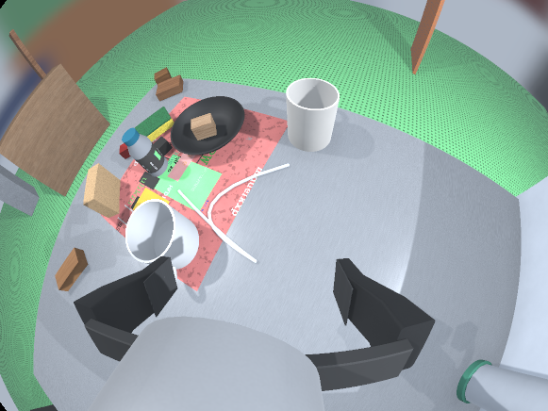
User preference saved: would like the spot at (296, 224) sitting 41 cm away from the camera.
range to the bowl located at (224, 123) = 41 cm.
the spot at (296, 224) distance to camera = 32 cm.
